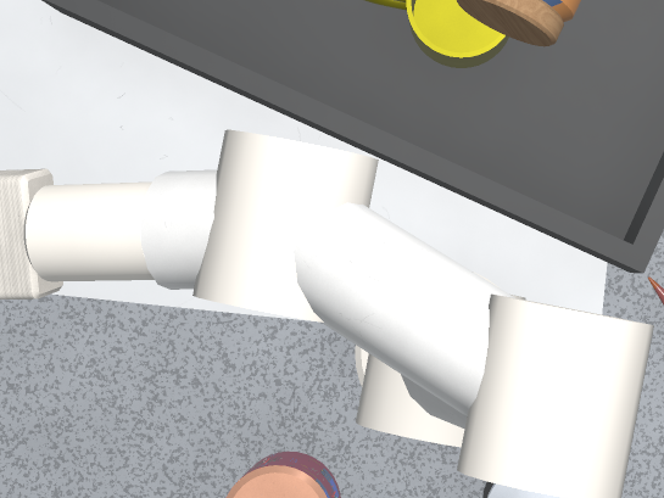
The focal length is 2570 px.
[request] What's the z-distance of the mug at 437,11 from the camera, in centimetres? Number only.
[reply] 163
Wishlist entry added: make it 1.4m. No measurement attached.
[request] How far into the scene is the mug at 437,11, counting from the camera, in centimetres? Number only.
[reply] 163
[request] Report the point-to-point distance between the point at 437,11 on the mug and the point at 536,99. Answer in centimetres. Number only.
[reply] 8
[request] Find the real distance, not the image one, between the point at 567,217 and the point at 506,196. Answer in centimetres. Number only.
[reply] 4
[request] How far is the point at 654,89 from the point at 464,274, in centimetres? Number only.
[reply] 37
